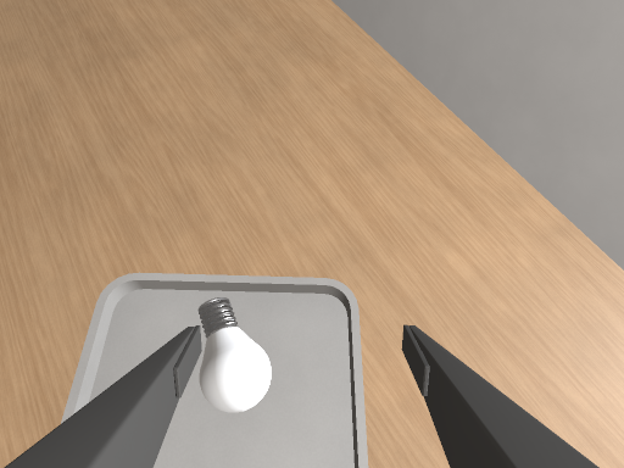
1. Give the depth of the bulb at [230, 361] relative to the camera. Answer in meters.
Approx. 0.147 m.
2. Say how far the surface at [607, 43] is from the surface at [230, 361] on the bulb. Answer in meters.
Approx. 0.407 m.
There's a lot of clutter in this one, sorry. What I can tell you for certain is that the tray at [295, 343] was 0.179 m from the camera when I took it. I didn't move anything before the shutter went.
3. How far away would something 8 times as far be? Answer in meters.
1.432 m.
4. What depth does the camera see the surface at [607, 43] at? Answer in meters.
Approx. 0.348 m.
